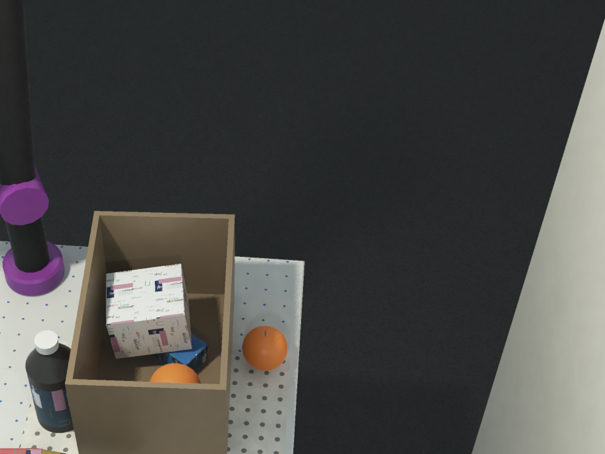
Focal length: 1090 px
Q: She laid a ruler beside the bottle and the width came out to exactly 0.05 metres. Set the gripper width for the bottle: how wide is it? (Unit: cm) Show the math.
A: Real size = 5.0 cm (your figure)
So the width is 5.0 cm.
